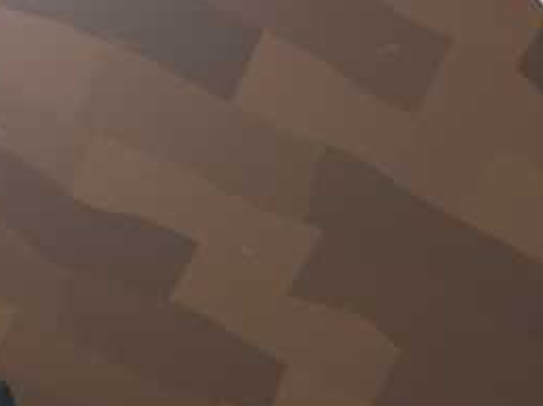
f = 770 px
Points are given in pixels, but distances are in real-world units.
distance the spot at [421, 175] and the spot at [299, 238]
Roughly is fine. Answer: Just about 0.06 m.
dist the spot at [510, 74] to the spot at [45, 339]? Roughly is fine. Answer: The distance is about 0.24 m.
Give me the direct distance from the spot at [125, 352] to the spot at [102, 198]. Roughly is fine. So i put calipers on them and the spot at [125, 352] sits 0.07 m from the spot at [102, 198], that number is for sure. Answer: 0.07 m, as you mentioned.
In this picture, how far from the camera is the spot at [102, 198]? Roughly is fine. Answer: The camera is 0.33 m from the spot at [102, 198].
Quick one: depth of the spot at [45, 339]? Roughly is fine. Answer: The camera is 0.36 m from the spot at [45, 339].
